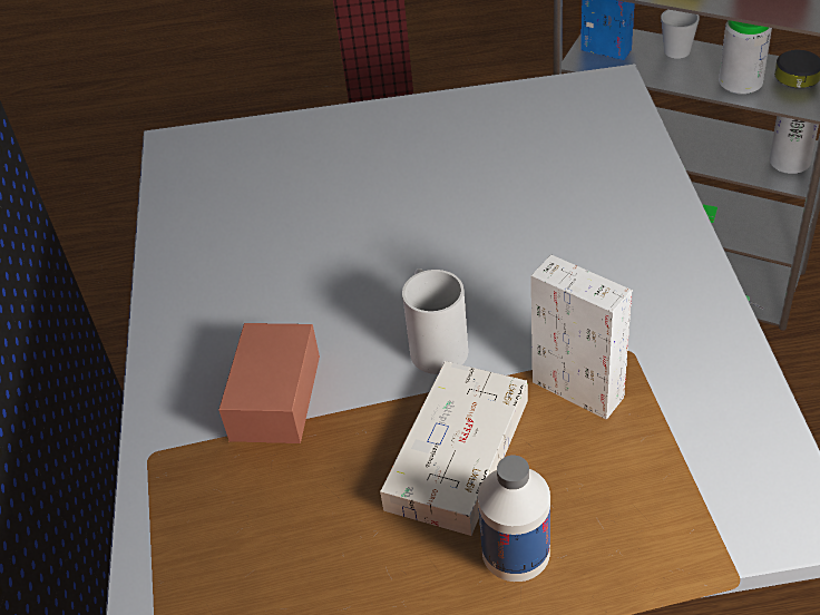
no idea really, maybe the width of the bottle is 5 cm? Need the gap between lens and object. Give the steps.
Real size: about 6.6 cm
Opposite edges: (479, 518), (549, 518)
Size in pixels = 549 - 479 = 70 px
Focal length: about 1120 px
Distance from the camera = focal length * real size / size in pixels = 1120 * 6.6 / 70 = 105.6 cm
